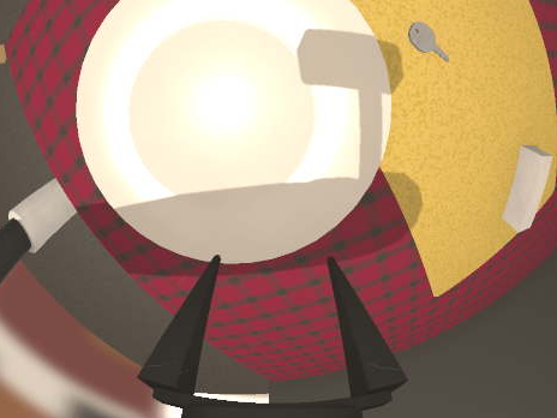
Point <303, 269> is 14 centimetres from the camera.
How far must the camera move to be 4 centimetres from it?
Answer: 10 centimetres
